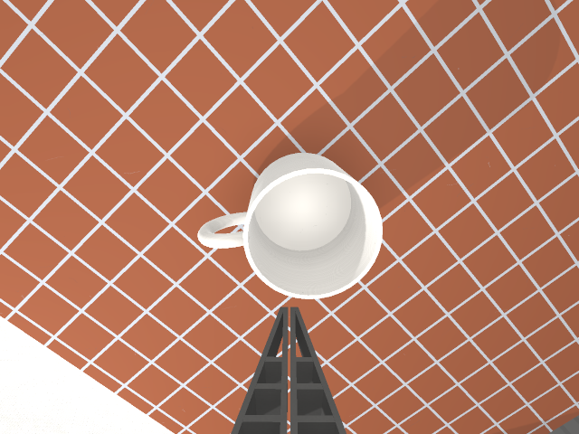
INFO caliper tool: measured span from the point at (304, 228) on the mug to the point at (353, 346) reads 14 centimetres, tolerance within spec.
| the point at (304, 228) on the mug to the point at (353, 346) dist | 14 centimetres |
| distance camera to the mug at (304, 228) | 28 centimetres |
